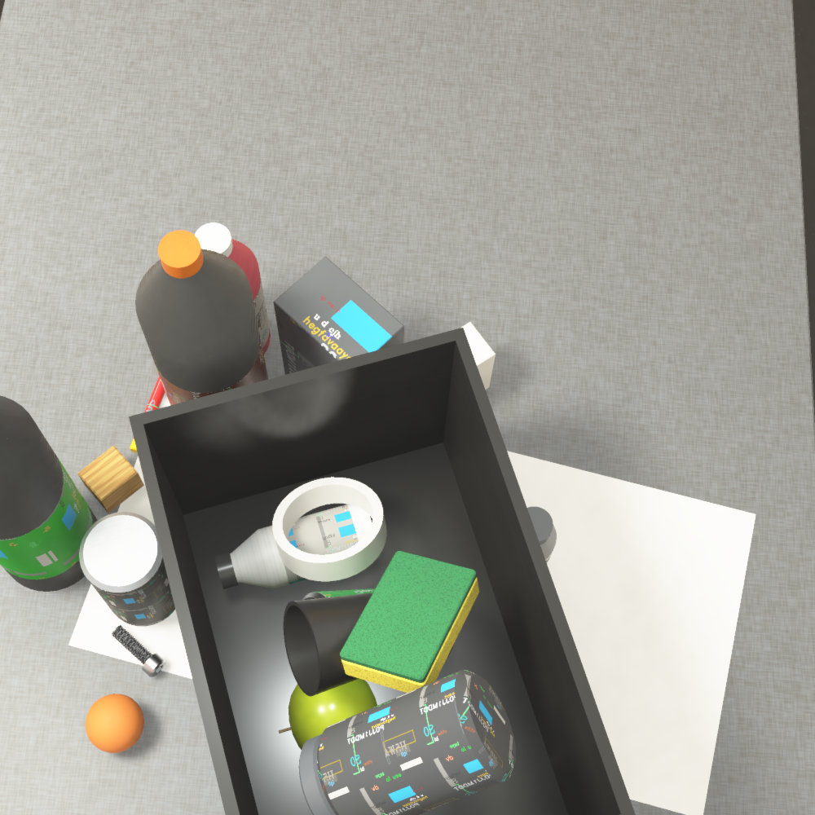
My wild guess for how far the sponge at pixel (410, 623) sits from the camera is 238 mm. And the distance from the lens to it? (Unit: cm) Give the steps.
True size ~ 10.5 cm
Endpoints: (378, 684), (440, 560)
Apparent size = sqrt((440 - 378)**2 + (684 - 560)**2) = 139 px
Focal length ~ 1350 px
Depth = focal length * true size / apparent size = 1350 * 10.5 / 139 = 102.0 cm
